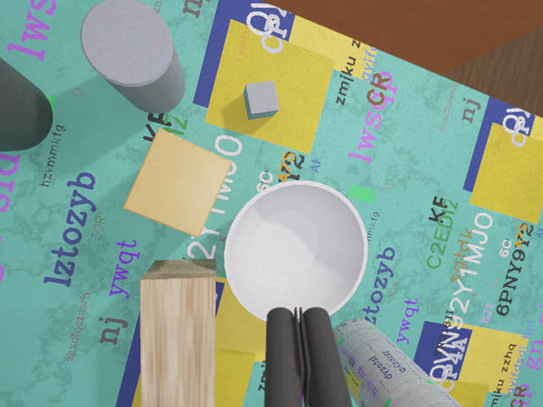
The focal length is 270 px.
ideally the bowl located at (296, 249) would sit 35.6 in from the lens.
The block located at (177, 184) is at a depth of 6.1 in.
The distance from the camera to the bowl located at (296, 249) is 9.2 in.
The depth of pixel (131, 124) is 8 in.
